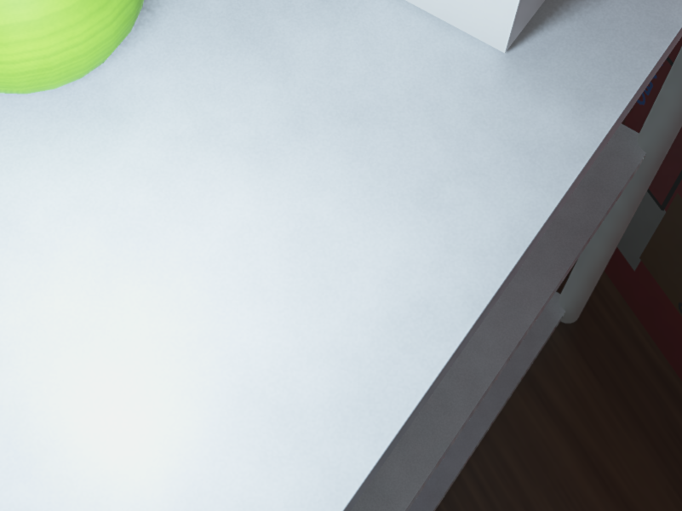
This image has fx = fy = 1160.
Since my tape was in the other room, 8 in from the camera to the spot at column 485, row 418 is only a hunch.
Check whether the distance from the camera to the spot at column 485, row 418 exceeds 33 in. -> No.
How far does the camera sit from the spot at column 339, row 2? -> Around 14 in.
